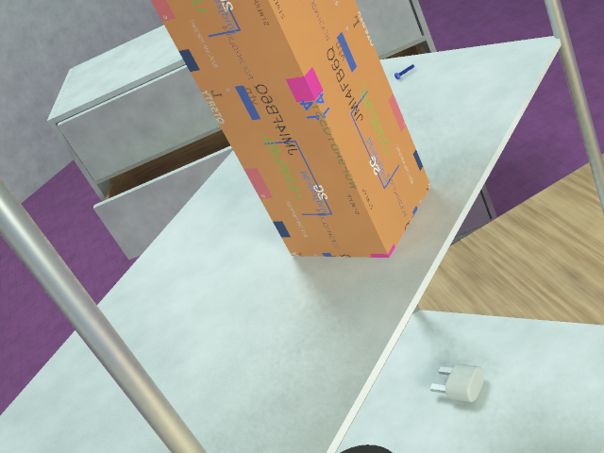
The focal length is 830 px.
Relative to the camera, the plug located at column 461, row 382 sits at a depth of 773 millimetres.
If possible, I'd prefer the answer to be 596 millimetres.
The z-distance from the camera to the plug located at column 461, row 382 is 773 millimetres.
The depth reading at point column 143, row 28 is 4122 millimetres.
